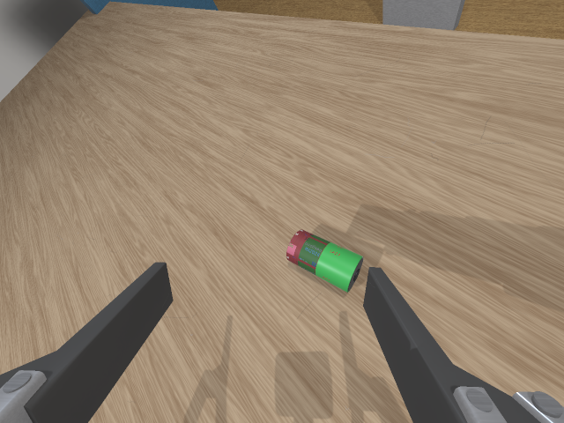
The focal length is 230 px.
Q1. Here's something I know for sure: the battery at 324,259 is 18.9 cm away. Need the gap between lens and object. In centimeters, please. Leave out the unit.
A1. 18.9

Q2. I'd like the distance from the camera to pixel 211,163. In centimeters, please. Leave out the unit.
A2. 33.6

